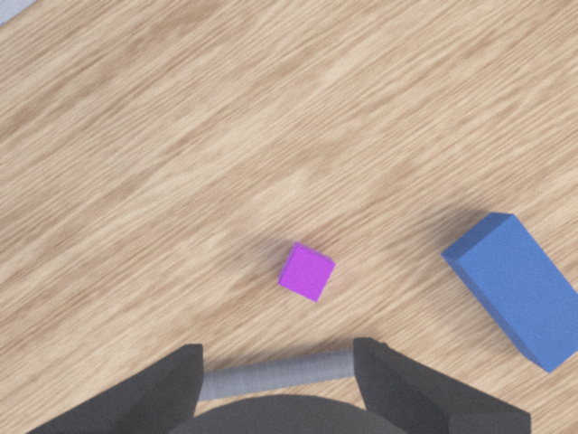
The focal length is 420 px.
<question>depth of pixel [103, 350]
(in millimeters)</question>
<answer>Approximately 262 millimetres.</answer>
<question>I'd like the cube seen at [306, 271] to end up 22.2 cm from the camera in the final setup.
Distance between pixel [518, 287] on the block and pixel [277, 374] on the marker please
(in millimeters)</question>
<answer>About 146 millimetres apart.</answer>
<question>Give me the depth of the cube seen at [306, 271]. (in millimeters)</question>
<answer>Estimated at 236 millimetres.</answer>
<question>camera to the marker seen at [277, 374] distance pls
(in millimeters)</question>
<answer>Somewhere near 248 millimetres.</answer>
